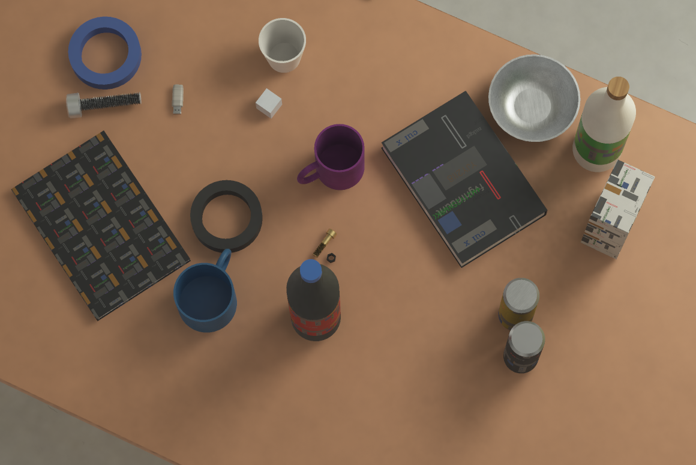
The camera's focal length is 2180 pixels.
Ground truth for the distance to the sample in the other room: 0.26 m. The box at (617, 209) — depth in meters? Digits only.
3.18
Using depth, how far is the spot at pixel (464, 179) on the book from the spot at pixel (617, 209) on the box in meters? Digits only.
0.27
